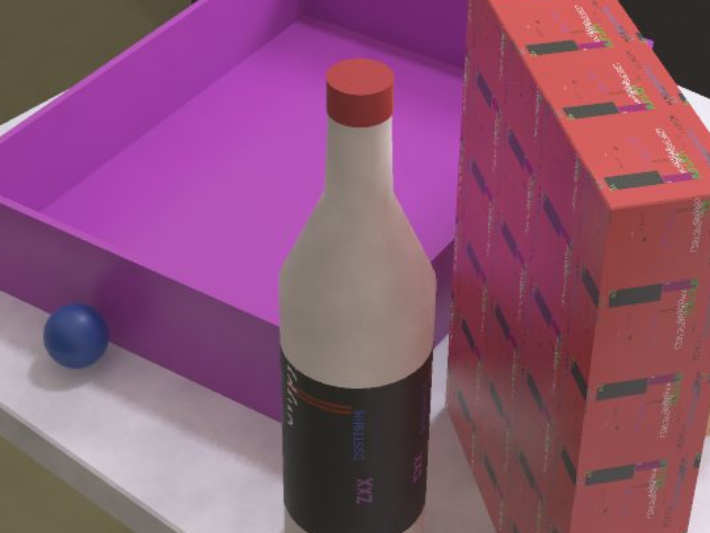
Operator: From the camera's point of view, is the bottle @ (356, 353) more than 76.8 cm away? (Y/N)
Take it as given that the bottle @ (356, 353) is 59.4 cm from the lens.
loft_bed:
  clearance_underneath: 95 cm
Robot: N
